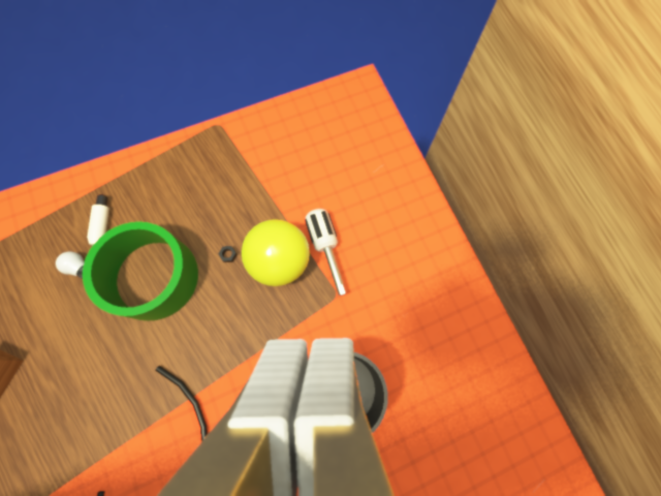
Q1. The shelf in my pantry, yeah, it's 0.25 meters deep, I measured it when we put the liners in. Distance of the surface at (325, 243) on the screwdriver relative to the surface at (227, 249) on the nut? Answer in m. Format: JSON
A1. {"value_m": 0.107}

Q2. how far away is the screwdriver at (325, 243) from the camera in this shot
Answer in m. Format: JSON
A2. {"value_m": 0.421}

